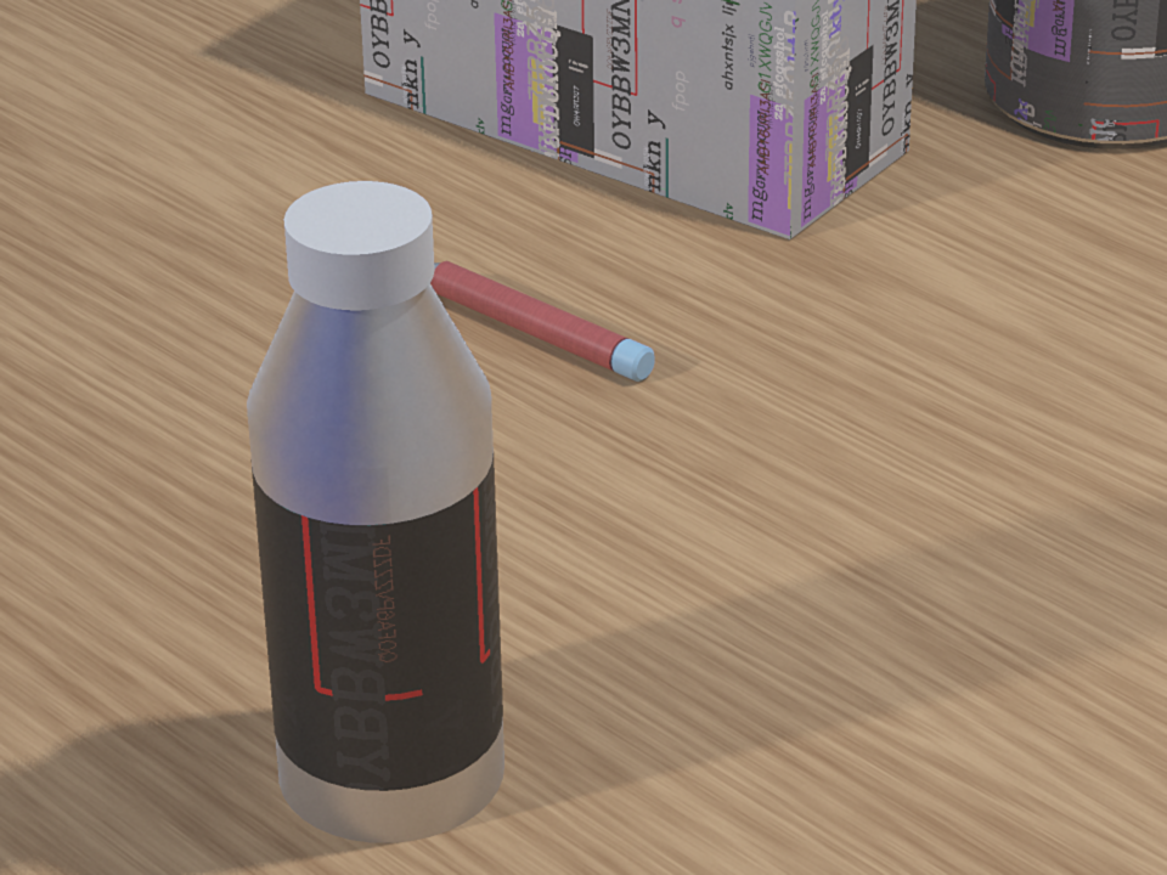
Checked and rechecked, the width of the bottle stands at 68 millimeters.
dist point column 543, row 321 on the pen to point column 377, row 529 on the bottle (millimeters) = 299
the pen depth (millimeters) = 1185
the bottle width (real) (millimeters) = 68
